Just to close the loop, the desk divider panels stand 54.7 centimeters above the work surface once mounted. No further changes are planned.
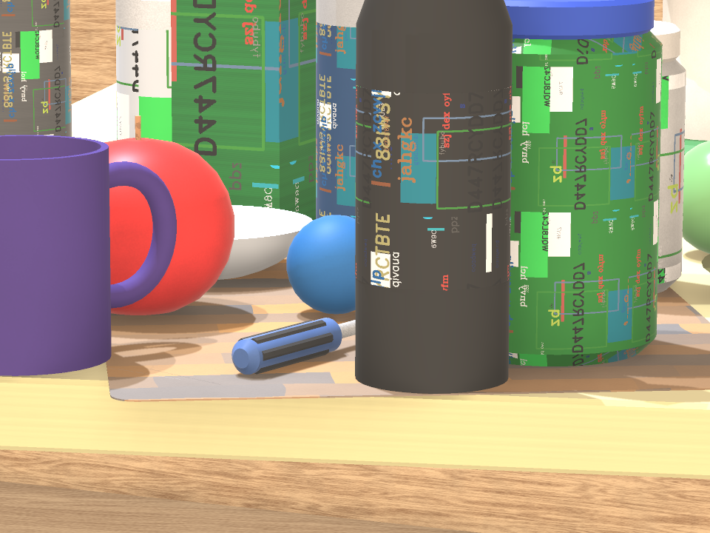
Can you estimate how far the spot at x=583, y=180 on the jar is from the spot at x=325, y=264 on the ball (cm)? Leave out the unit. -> 14.7
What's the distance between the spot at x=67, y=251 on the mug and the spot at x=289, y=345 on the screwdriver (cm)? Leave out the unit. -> 9.5
